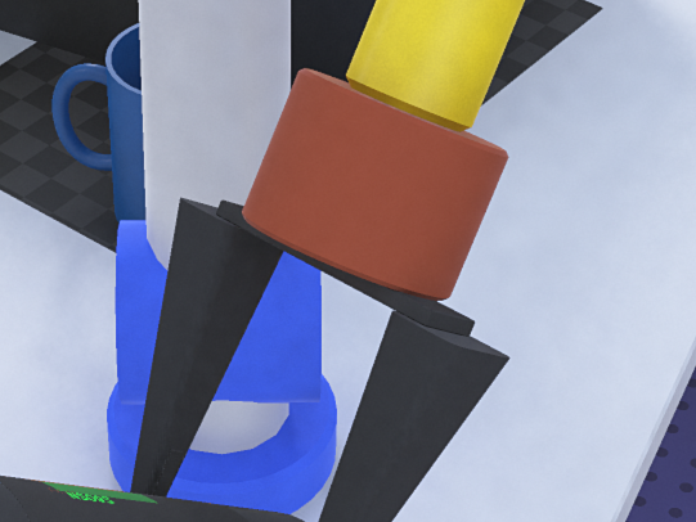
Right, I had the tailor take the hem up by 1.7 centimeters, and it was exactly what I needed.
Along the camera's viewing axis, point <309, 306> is 107.4 centimeters out.
